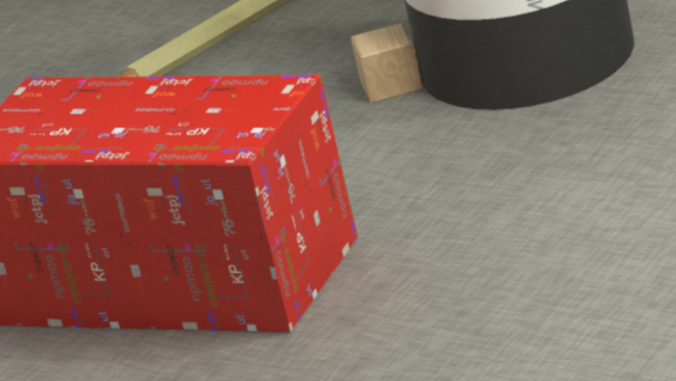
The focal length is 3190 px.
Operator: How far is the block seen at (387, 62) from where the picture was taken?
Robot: Roughly 1277 millimeters
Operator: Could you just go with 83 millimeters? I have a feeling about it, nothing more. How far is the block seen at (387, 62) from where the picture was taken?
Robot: Roughly 1277 millimeters
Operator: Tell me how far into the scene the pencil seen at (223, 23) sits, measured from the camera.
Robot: Roughly 1364 millimeters
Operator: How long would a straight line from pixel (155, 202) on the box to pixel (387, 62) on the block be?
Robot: Roughly 181 millimeters
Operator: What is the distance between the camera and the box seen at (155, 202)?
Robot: Roughly 1126 millimeters
